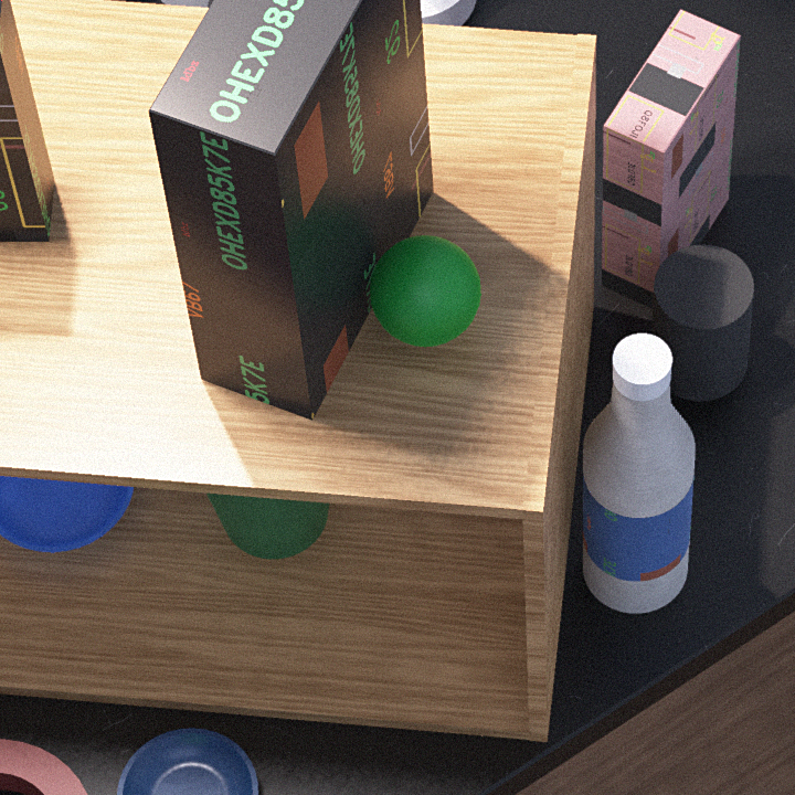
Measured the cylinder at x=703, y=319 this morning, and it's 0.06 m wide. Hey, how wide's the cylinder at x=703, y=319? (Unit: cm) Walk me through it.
Actual span = 6.0 cm (from the question)
No estimate is needed, so the answer is 6.0 cm.
